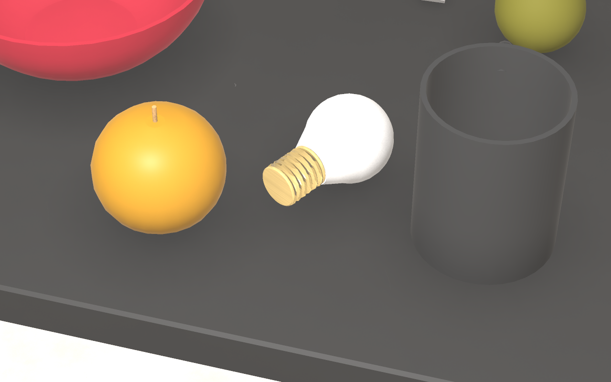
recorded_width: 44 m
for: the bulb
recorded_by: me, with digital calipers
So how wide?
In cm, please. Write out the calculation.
44 m can't be right, so I'll go by the picture.
Depth ≈ 91.5 cm
Opposite edges: (302, 132), (361, 181)
Size in the image = √((361 − 302)² + (181 − 132)²) = 77 px
Focal length ≈ 1620 px
Real size = depth × size in the image ÷ focal length = 91.5 × 77 ÷ 1620 = 4.3 cm
